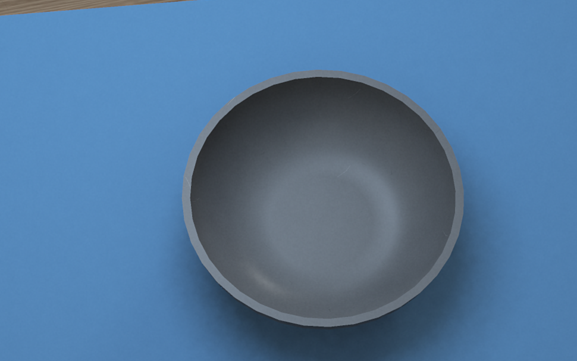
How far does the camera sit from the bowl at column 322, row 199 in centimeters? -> 77.9
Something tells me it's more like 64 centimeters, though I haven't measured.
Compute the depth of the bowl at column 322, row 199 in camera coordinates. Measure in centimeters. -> 77.9
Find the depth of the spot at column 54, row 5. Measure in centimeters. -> 221.3
